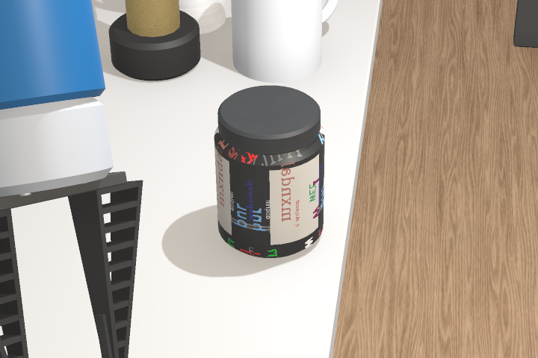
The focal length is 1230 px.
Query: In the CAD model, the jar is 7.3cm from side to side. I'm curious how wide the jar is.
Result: 7.3cm
